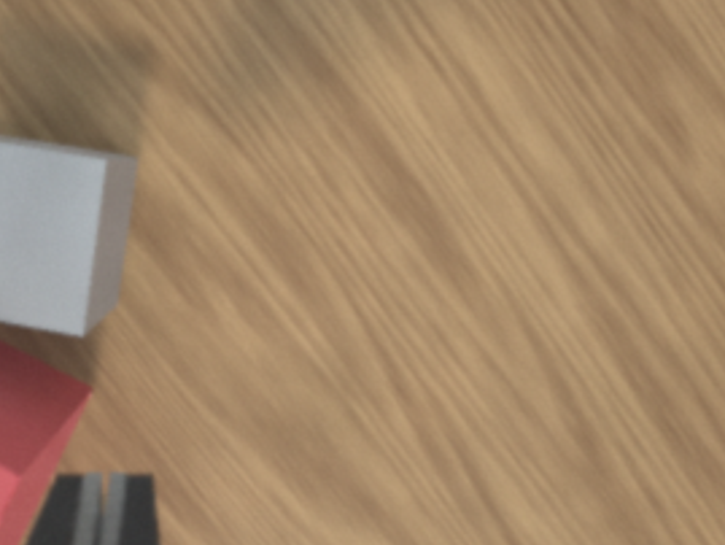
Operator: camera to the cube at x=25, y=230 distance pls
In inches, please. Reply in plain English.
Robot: The cube at x=25, y=230 has a depth from the camera of 6 inches.
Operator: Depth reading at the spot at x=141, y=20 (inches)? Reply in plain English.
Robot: Measured from the camera, the spot at x=141, y=20 is 7 inches away.
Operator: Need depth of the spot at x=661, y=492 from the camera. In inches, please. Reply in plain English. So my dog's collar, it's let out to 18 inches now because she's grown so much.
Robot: The camera sees the spot at x=661, y=492 at a depth of 8 inches.
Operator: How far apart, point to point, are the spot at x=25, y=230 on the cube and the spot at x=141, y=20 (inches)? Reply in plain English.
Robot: The distance from the spot at x=25, y=230 on the cube to the spot at x=141, y=20 is 2 inches.
